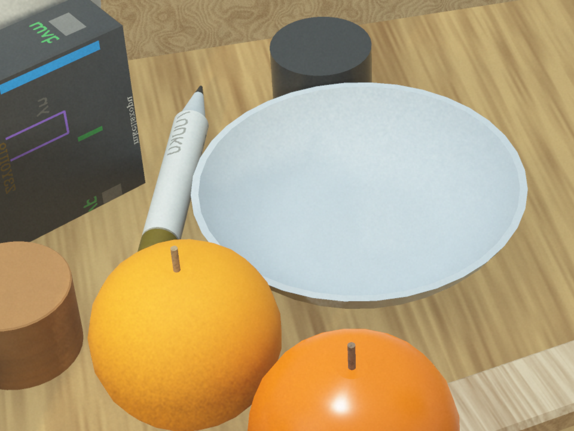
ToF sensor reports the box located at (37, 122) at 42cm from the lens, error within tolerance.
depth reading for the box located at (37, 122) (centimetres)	42
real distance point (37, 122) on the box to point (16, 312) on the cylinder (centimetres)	6.2
